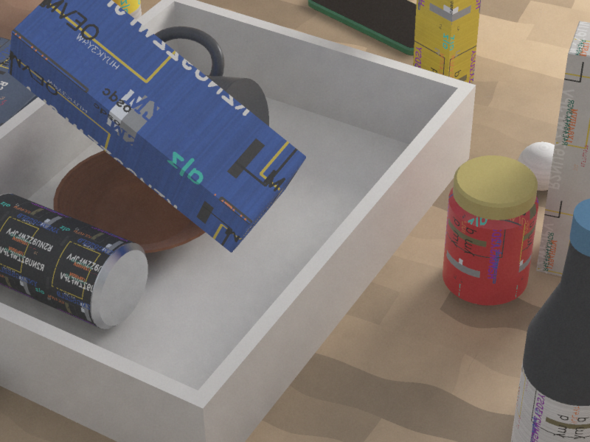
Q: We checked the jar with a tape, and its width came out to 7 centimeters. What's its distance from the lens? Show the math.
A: Physical span = 7.0 cm, as given
Edge pixels: (446, 226), (534, 234)
Span in pixels = sqrt((534 - 446)**2 + (234 - 226)**2) = 88 px
Focal length ~ 1300 px
Distance = focal length * physical span / span in pixels = 1300 * 7.0 / 88 = 103.4 cm
